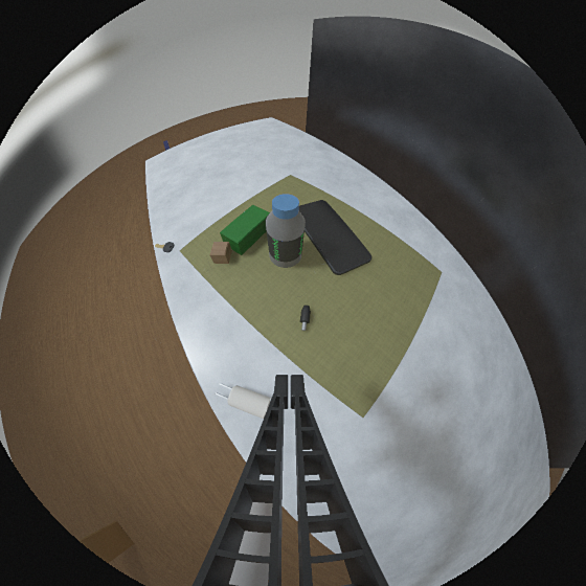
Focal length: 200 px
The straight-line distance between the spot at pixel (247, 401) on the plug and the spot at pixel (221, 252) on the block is 19.5 cm.
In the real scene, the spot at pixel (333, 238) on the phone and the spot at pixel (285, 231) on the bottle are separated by 11 cm, point to point.
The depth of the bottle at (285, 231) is 22.4 cm.
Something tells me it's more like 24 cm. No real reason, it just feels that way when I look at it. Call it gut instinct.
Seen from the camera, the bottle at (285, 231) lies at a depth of 22.4 cm.
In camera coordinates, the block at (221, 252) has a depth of 26.9 cm.
